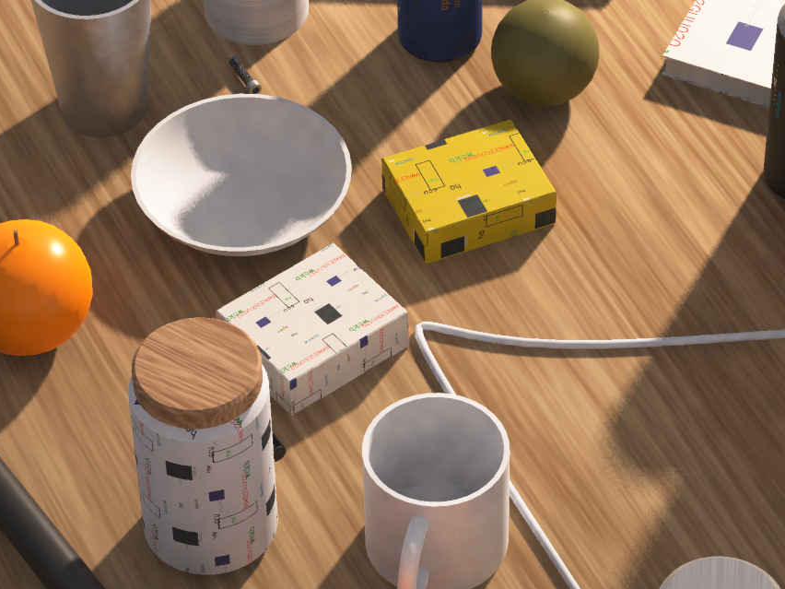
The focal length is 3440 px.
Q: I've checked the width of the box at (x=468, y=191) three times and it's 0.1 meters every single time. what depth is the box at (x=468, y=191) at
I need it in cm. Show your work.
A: Real size ≈ 10.0 cm (from the question)
Endpoints: (396, 213), (540, 168)
Size in pixels = √((540 − 396)² + (213 − 168)²) = 151 px
Depth = focal length × real size ÷ size in pixels = 3440 × 10.0 ÷ 151 = 227.8 cm
